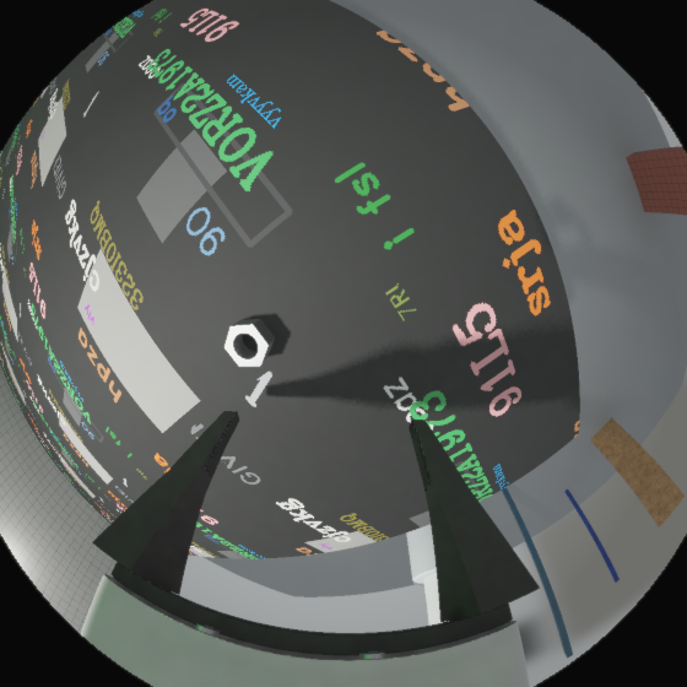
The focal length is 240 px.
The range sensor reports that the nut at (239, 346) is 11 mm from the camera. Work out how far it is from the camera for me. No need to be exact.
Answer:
I think there's been a mix-up: it looks like 11 cm, not 11 mm.
